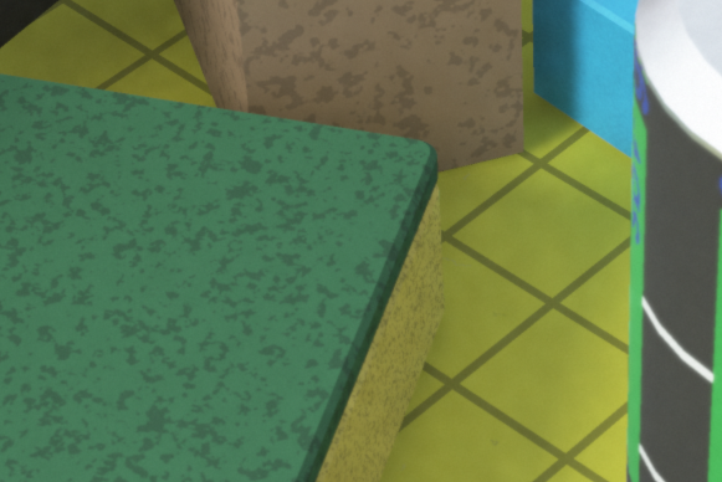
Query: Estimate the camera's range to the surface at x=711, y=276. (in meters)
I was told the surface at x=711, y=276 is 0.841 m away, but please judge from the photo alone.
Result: 0.278
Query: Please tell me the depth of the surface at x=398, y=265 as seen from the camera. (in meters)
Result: 0.398
